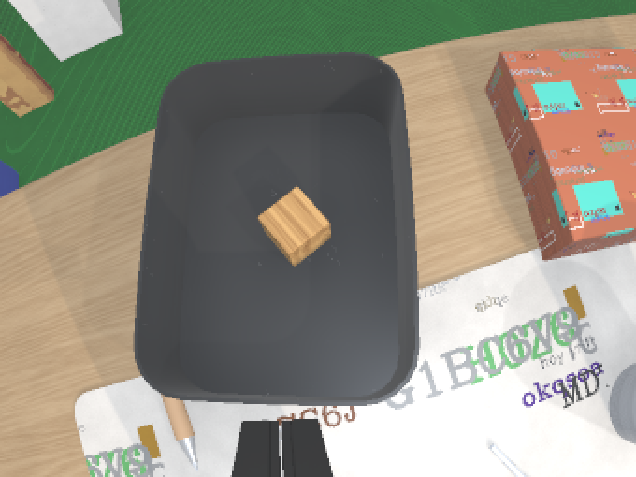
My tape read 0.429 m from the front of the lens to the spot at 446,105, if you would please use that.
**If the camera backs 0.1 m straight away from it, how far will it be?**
0.529 m

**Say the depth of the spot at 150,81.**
1.778 m

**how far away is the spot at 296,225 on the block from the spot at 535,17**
1.996 m

